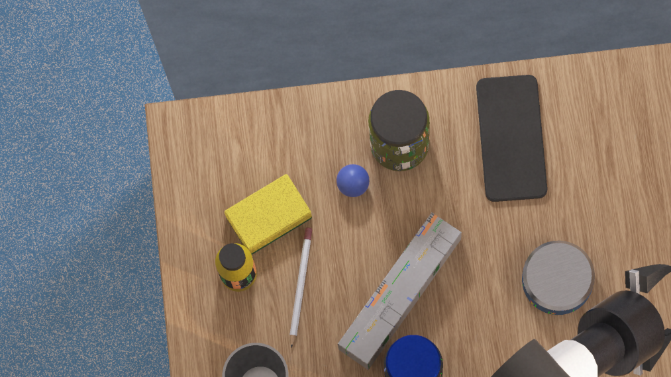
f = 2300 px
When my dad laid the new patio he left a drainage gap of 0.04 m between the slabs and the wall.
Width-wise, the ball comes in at 0.04 m.
